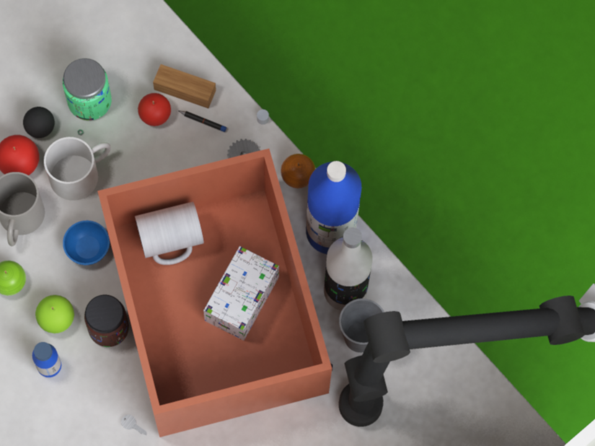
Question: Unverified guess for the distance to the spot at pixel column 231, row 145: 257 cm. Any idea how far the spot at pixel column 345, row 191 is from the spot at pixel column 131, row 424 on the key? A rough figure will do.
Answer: 55 cm

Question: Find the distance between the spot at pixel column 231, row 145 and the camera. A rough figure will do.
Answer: 342 cm

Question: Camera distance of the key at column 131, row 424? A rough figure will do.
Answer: 326 cm

